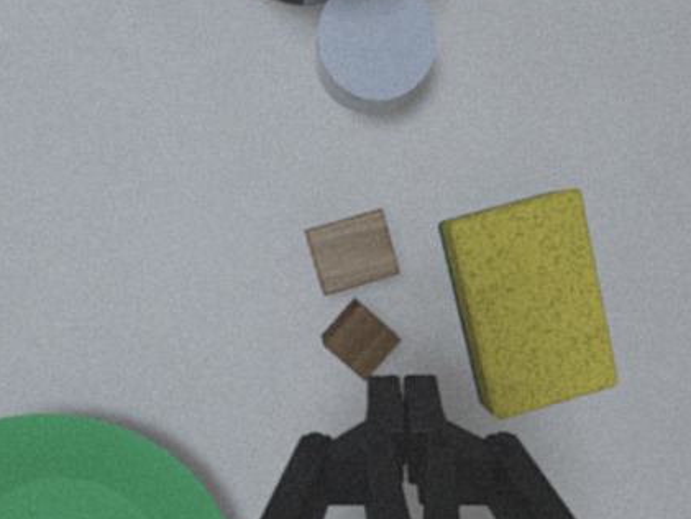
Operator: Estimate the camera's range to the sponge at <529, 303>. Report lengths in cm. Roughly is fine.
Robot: 26 cm
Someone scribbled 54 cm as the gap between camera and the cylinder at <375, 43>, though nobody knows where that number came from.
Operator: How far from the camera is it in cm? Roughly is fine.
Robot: 24 cm
